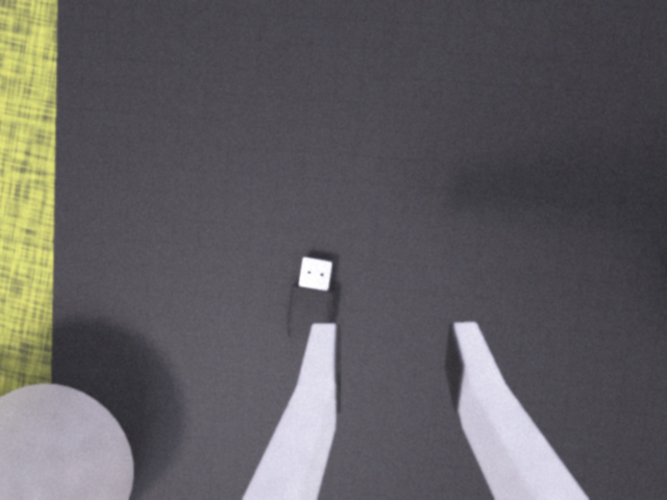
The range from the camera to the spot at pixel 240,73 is 21.4 centimeters.
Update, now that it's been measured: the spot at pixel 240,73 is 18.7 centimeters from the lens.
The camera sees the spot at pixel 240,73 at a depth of 18.7 centimeters.
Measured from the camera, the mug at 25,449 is 16.8 centimeters away.
